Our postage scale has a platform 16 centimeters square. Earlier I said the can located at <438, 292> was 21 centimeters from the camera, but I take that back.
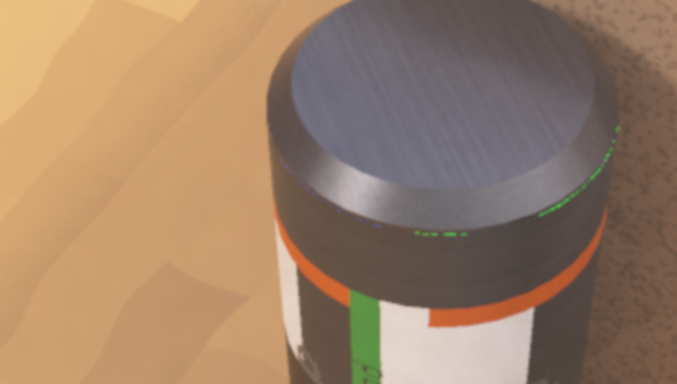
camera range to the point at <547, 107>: 24 centimeters
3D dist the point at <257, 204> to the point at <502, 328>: 17 centimeters
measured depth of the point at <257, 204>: 41 centimeters
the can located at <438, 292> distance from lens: 24 centimeters
